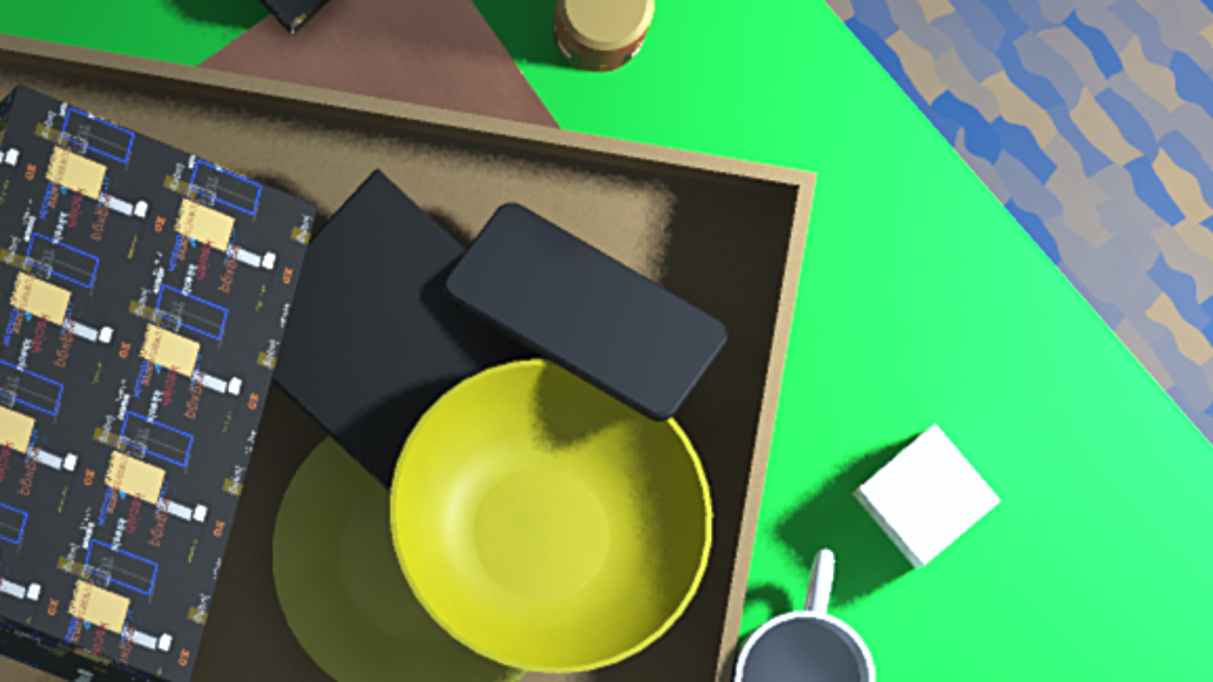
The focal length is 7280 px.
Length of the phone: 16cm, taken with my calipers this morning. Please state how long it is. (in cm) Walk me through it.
True size ≈ 16.0 cm (as stated)
No estimate is needed, so the answer is 16.0 cm.
